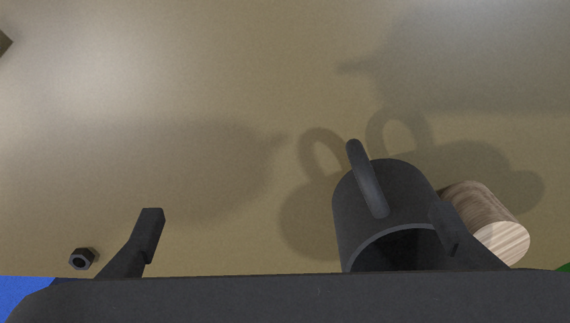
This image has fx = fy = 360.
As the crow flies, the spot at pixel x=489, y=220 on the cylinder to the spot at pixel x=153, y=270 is 10.1 inches.
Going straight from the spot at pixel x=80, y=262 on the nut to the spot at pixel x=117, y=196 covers 3 inches.
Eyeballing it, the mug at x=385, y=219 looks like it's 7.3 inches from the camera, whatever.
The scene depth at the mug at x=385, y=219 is 7.7 inches.
